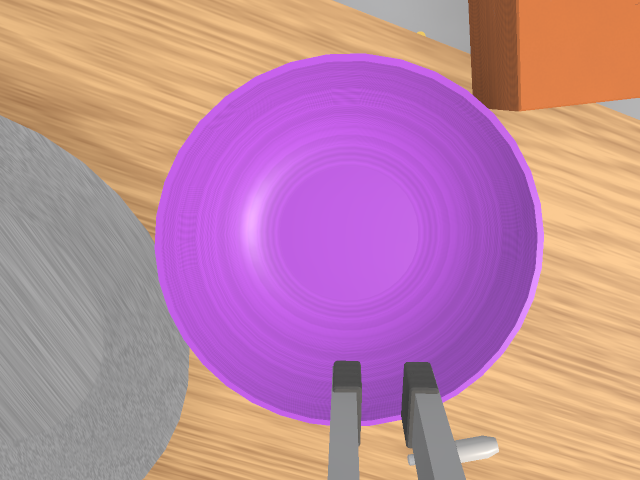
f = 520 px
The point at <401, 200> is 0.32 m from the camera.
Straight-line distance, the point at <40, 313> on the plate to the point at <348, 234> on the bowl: 0.2 m.
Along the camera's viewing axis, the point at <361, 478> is 0.38 m out.
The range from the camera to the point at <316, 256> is 0.33 m.
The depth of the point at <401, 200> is 0.32 m.
